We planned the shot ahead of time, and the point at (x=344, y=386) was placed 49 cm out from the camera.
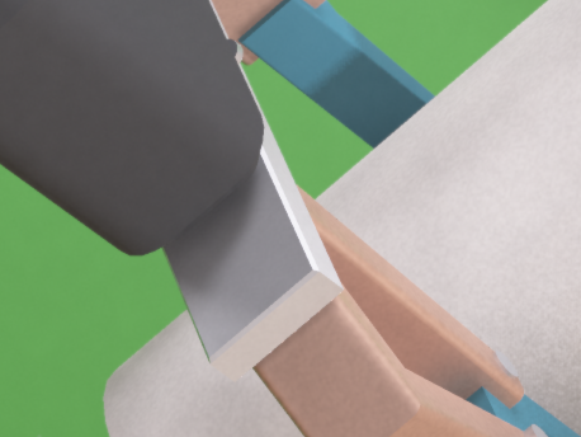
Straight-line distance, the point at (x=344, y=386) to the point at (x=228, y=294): 1.6 cm.
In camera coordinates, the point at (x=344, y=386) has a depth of 49 cm.
